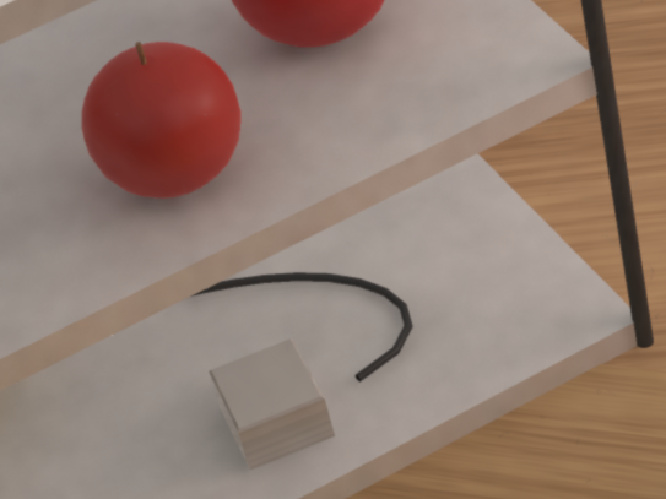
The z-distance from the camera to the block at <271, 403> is 1.182 m.
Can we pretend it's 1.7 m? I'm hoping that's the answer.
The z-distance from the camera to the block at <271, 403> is 1.182 m.
